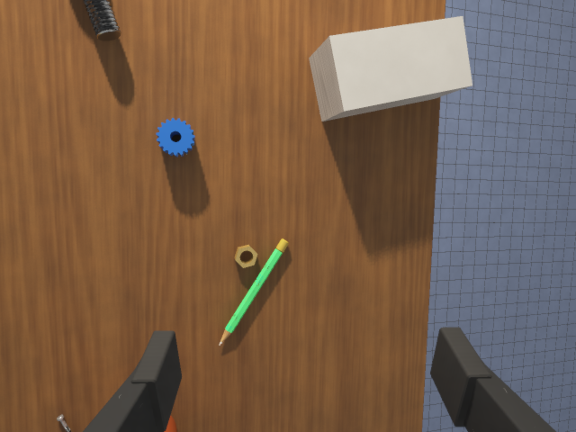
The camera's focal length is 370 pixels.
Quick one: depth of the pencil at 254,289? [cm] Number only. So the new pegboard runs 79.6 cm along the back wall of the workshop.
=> 36
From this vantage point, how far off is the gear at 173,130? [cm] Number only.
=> 31.4
